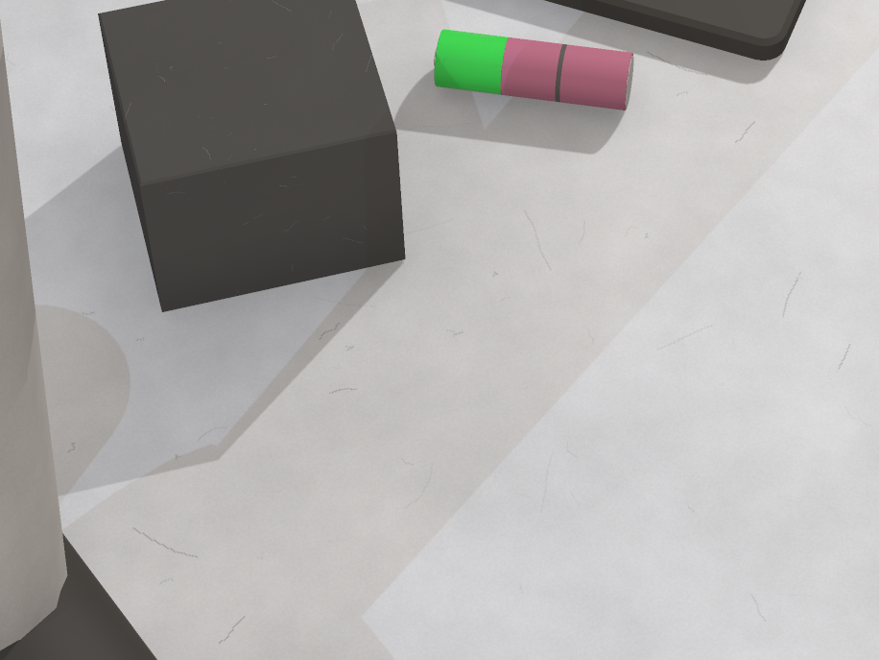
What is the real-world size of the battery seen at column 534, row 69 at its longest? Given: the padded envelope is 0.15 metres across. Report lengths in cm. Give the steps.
Depth ≈ 108.8 cm
Edges: (434, 57), (632, 82)
Apparent size = √((632 - 434)² + (82 - 57)²) = 200 px
Focal length ≈ 3040 px
Real size = depth · apparent size / focal length = 108.8 · 200 / 3040 = 7.2 cm
